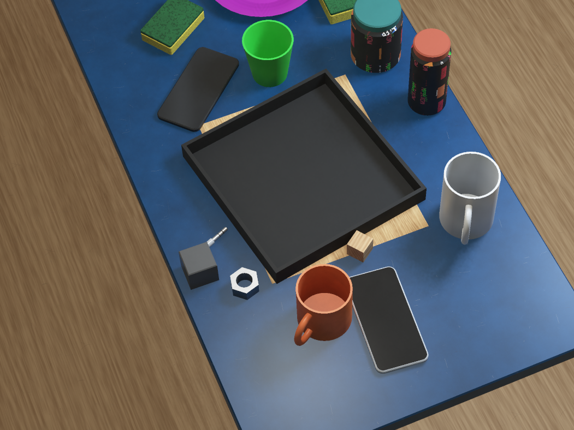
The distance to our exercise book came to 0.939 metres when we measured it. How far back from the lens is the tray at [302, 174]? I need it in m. 2.2 meters
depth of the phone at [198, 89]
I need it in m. 2.28 meters
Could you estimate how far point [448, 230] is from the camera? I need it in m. 2.13 meters
